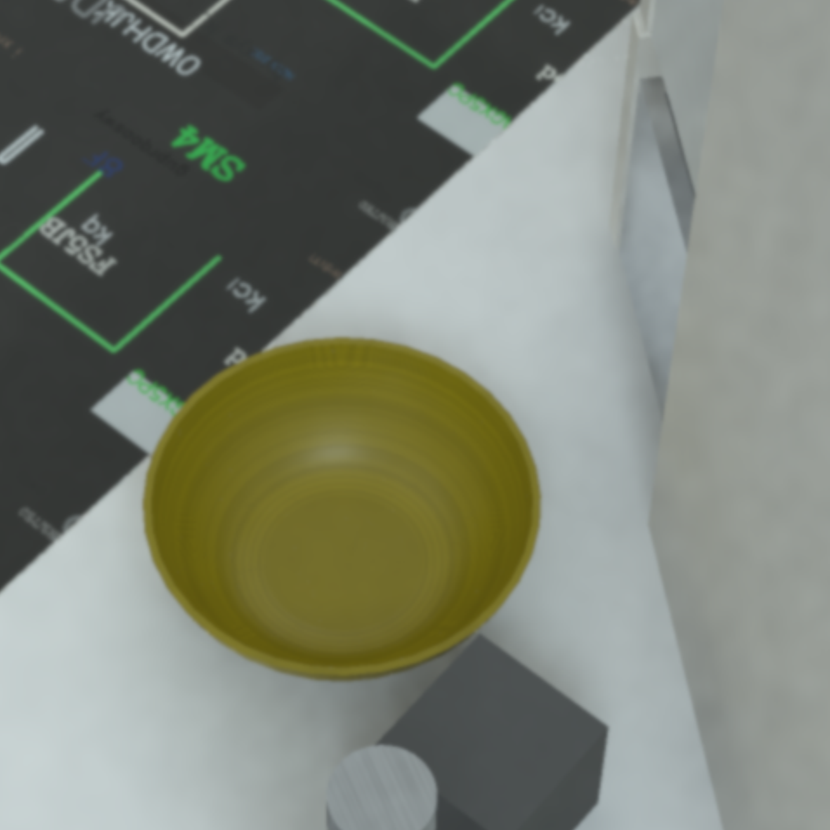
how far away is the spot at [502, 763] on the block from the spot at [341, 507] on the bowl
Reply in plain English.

The 3D distance between the spot at [341, 507] on the bowl and the spot at [502, 763] on the block comes to 15.5 cm.

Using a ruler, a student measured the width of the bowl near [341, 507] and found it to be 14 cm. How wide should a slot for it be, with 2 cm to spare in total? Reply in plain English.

That would be 16 cm.

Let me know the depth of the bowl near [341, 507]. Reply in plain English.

Seen from the camera, the bowl near [341, 507] lies at a depth of 117.1 cm.

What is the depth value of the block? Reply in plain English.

The camera sees the block at a depth of 104.6 cm.

